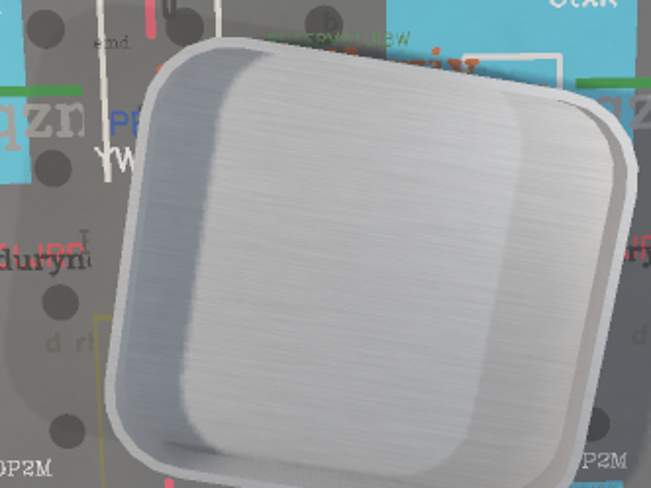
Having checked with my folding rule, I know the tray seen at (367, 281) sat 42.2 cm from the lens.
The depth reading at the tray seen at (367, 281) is 42.2 cm.
